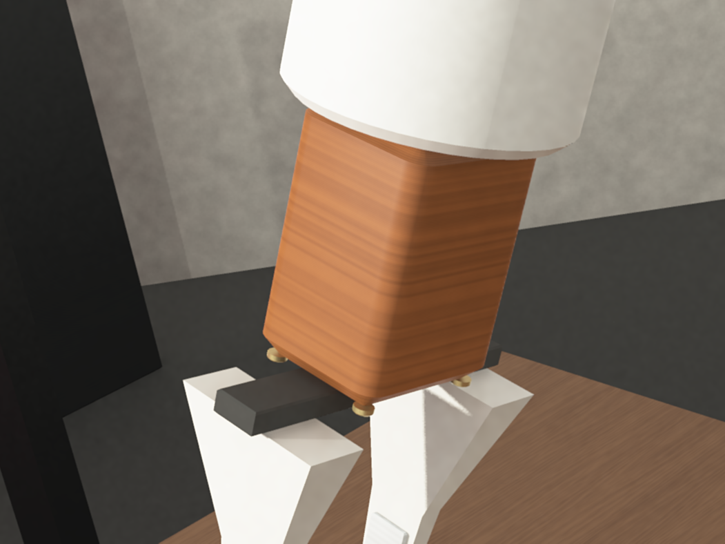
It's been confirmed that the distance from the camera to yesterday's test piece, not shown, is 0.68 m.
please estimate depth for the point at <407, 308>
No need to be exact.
0.33 m
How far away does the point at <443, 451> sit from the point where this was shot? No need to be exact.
0.38 m
